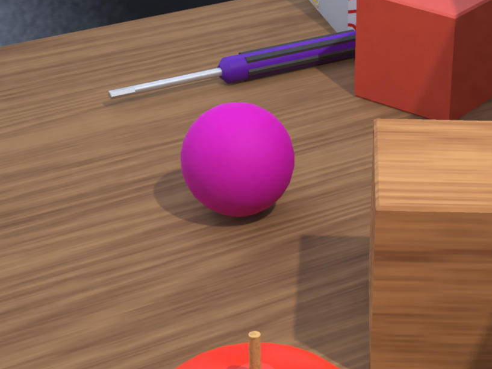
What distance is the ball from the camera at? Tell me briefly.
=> Relative to the camera, the ball sits at a depth of 44.9 centimetres.
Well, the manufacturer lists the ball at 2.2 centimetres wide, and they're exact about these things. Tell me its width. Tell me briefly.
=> Width-wise, the ball comes in at 2.2 centimetres.
